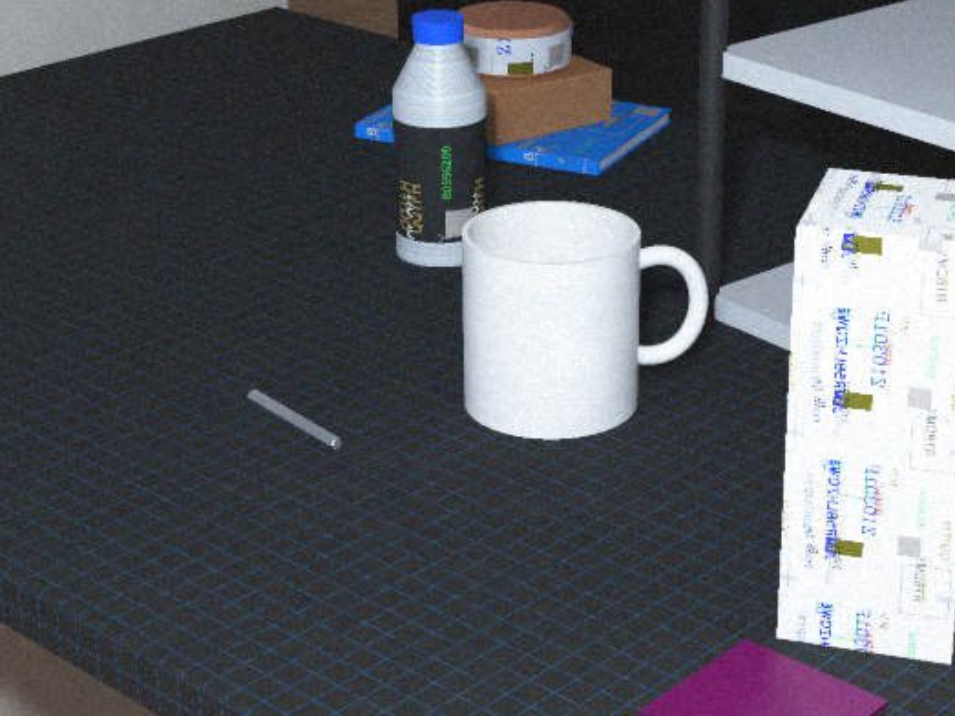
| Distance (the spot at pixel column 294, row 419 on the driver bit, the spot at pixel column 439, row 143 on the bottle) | 23.7 centimetres |
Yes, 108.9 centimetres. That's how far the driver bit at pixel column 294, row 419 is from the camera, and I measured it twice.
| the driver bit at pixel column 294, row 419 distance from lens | 108.9 centimetres |
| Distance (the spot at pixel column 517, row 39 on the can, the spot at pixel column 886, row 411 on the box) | 66.5 centimetres |
